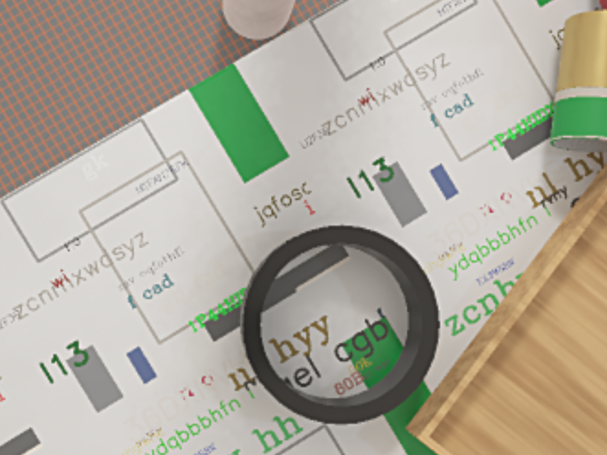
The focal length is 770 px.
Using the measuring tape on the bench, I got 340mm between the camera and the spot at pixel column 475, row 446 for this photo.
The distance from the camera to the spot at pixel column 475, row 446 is 340mm.
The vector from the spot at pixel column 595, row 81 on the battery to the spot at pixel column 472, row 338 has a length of 119mm.
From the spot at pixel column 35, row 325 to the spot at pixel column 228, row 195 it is 100mm.
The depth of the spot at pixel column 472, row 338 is 345mm.
